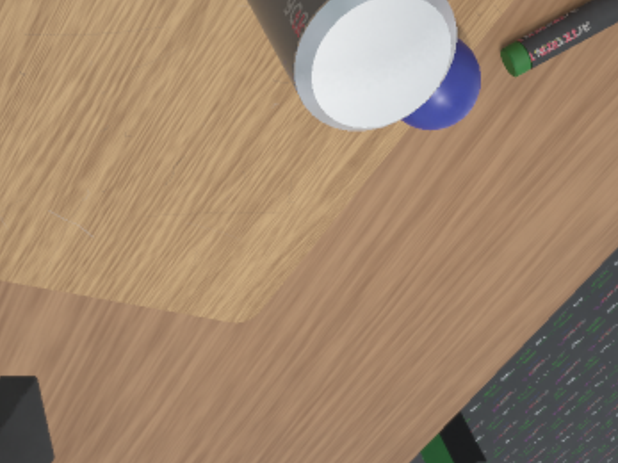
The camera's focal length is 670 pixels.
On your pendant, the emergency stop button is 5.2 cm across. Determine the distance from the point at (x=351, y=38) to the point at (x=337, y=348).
~38.4 cm

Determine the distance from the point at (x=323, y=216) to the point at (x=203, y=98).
~12.2 cm

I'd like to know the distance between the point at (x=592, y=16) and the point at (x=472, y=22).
~7 cm

